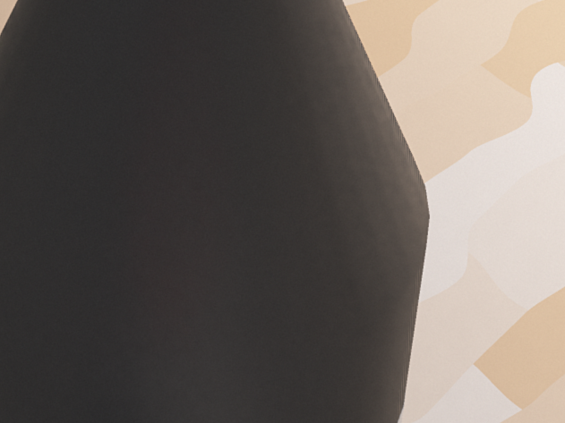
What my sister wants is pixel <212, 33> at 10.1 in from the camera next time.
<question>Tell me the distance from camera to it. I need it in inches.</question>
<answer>9.6 in</answer>
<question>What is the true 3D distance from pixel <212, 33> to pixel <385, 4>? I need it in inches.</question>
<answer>15.6 in</answer>
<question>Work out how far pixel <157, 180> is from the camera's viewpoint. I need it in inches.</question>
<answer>9.8 in</answer>
